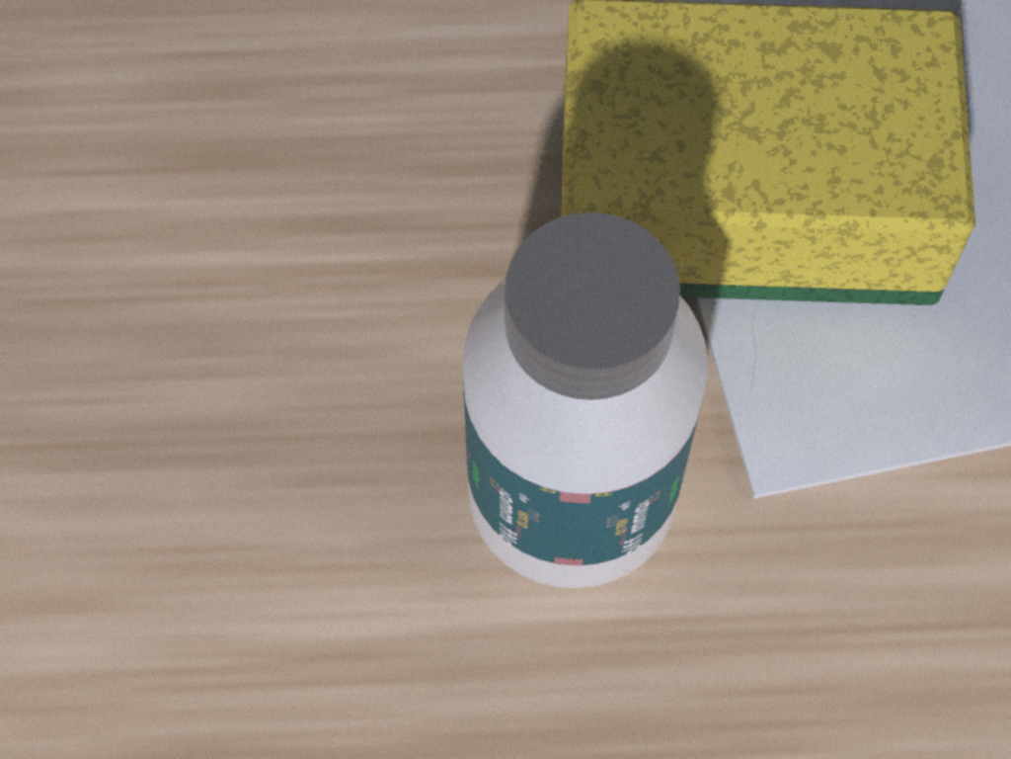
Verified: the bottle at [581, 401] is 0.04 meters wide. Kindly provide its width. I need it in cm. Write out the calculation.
True size ≈ 4.0 cm (from the question)
So the width is 4.0 cm.
